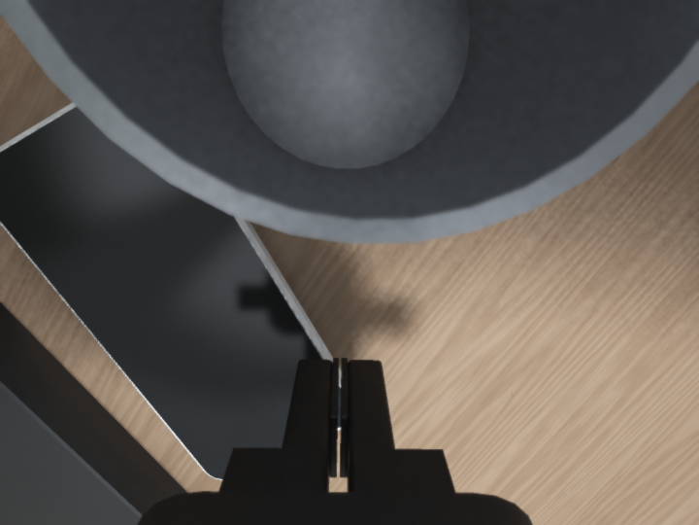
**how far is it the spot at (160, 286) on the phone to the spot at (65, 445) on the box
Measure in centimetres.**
6.8 cm

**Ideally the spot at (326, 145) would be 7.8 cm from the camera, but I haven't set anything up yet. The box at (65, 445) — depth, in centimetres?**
Approximately 14.1 cm.

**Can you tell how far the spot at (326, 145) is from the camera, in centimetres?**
Around 13.3 cm.

